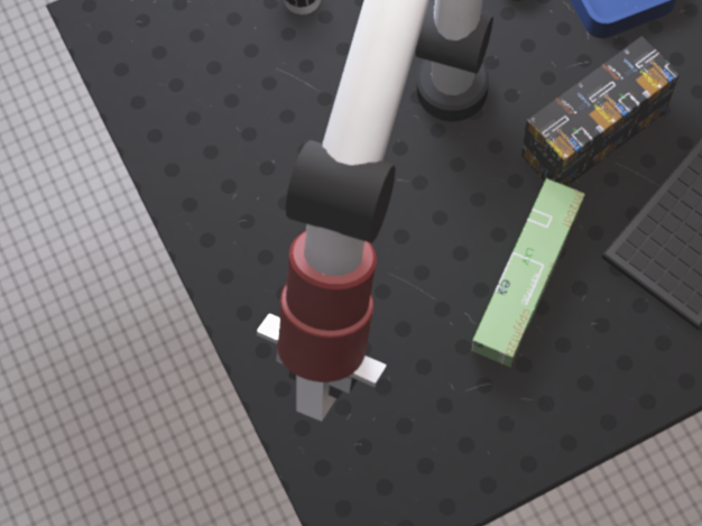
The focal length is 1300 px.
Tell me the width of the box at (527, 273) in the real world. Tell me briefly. Just about 0.05 meters.
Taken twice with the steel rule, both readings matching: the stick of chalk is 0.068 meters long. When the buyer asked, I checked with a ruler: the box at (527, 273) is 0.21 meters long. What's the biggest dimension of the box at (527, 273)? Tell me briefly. 0.21 meters.
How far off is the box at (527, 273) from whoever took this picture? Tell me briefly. 1.4 meters from the camera.
